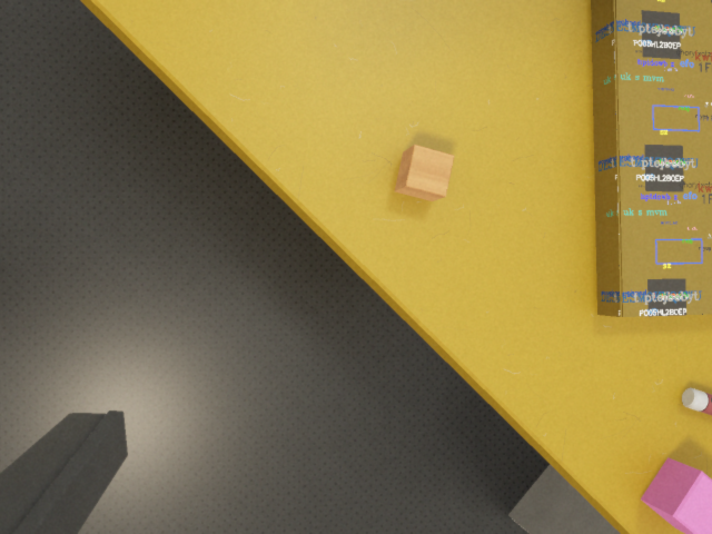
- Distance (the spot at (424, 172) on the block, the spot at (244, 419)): 80.9 cm
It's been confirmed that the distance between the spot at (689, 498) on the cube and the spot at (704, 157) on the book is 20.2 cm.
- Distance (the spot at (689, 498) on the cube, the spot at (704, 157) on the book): 20.2 cm
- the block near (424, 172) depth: 35.3 cm
